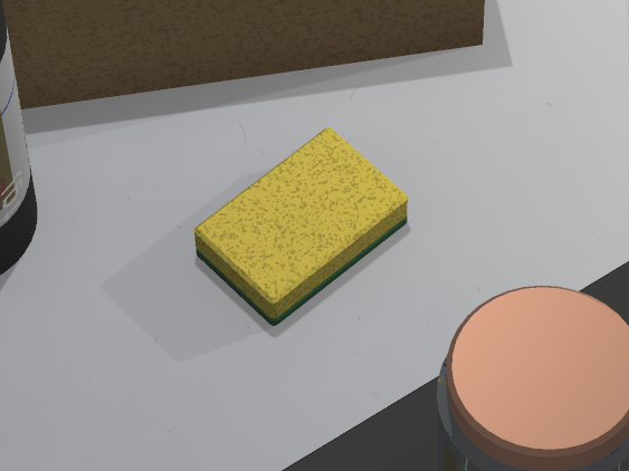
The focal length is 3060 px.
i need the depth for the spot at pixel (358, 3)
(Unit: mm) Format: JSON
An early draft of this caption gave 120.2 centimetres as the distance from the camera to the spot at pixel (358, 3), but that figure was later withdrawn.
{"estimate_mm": 1574}
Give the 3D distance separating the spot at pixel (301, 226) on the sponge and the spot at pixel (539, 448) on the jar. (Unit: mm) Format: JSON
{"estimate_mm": 475}
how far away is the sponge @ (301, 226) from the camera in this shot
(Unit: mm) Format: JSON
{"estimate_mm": 1533}
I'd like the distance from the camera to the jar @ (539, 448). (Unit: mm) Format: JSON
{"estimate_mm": 1072}
